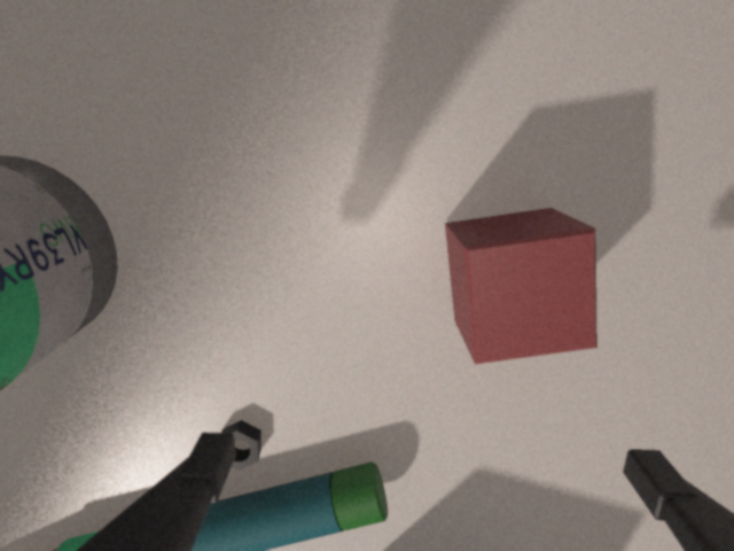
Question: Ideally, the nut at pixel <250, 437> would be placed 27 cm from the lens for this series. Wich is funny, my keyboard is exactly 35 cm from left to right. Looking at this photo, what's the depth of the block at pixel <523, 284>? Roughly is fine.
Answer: 12 cm

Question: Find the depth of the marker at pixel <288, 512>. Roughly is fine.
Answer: 16 cm

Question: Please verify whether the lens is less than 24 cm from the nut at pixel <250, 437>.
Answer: Yes

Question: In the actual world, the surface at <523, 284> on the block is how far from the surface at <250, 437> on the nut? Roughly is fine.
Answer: 10 cm

